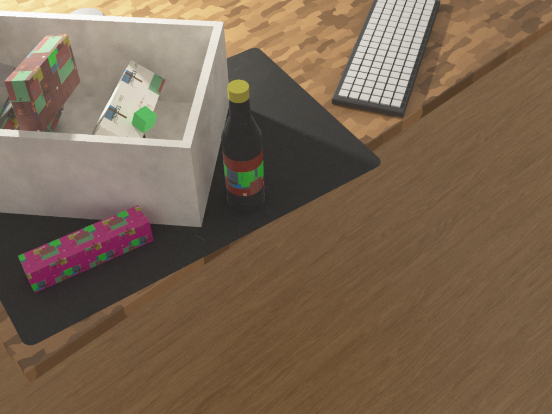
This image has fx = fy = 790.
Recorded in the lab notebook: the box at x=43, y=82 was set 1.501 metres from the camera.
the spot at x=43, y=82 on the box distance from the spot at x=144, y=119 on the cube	0.201 metres
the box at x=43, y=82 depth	1.501 metres
